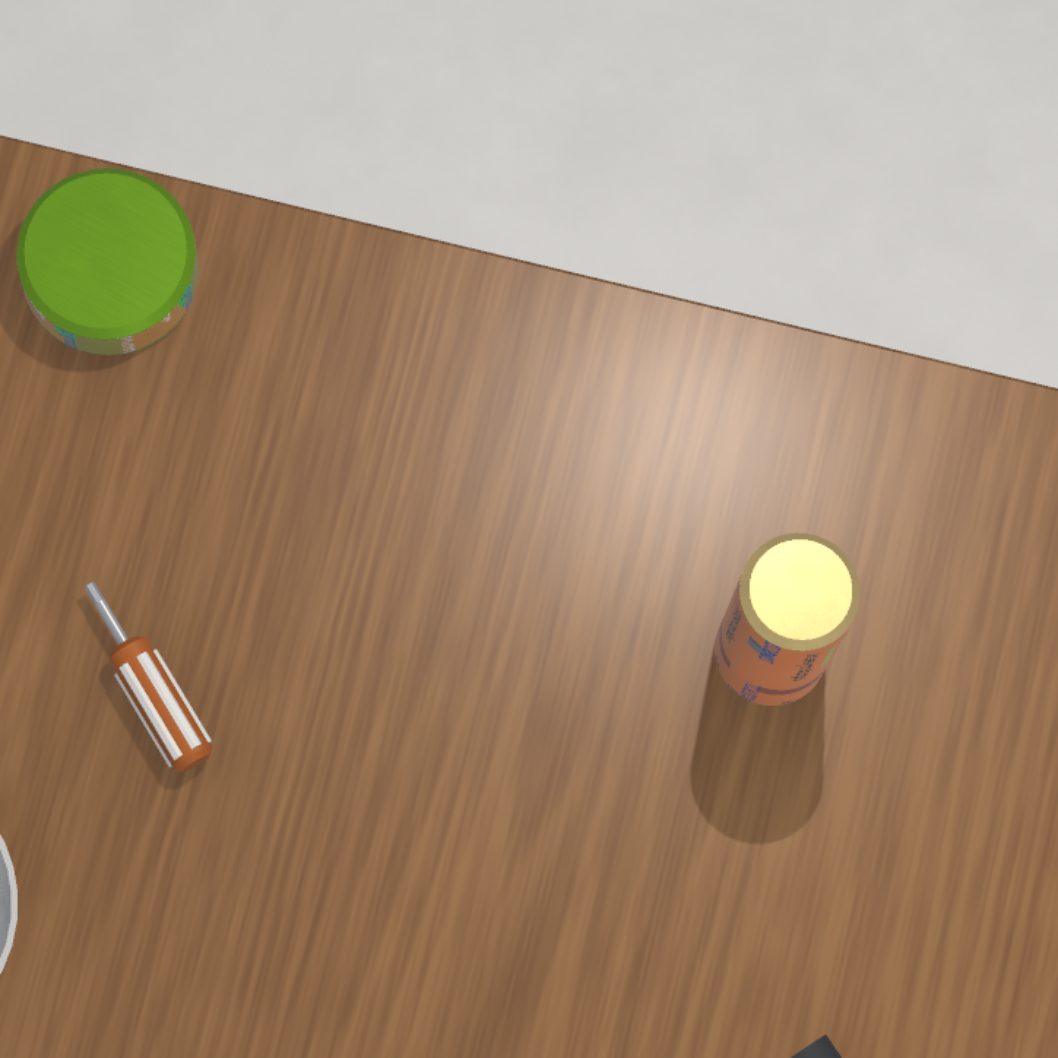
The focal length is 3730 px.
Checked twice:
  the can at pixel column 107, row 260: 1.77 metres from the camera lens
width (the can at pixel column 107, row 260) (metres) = 0.08
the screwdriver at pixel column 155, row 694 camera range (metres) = 1.74
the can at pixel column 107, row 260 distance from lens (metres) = 1.77
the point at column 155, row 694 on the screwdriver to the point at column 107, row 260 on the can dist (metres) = 0.21
